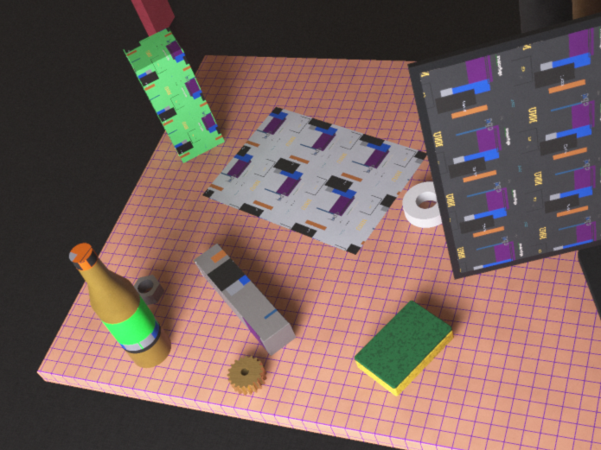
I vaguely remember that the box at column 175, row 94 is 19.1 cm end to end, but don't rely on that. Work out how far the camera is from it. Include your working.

Physical span ≈ 21.0 cm
Endpoints: (146, 38), (205, 151)
Span in pixels = √((205 − 146)² + (151 − 38)²) = 127 px
Focal length ≈ 930 px
Depth = focal length × physical span ÷ span in pixels = 930 × 21.0 ÷ 127 = 153.8 cm
